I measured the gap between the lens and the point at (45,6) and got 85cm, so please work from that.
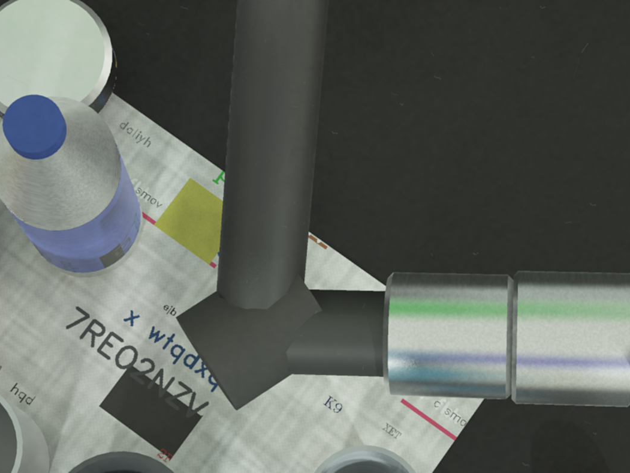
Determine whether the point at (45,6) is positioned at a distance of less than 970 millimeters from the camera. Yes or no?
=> Yes
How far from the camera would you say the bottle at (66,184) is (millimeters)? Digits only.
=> 714
